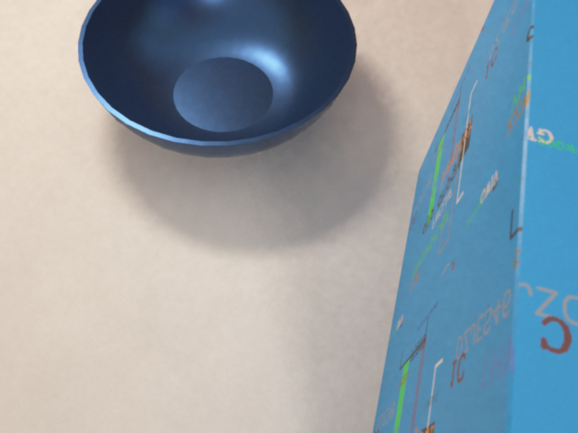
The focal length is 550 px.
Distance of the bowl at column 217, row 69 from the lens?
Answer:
428 millimeters.
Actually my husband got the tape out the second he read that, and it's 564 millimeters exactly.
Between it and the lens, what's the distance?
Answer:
564 millimeters.
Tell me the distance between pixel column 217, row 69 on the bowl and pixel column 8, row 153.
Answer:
215 millimeters.
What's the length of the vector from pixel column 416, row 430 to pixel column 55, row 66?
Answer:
493 millimeters.
